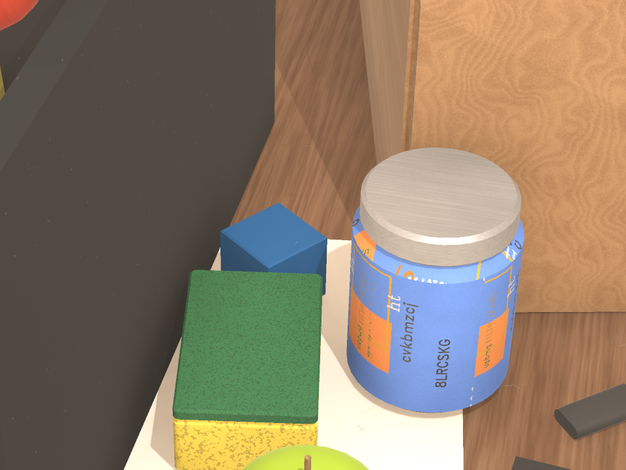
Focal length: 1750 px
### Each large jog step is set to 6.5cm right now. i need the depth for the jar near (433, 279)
Approximately 71.8cm.

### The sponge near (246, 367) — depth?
Approximately 73.8cm.

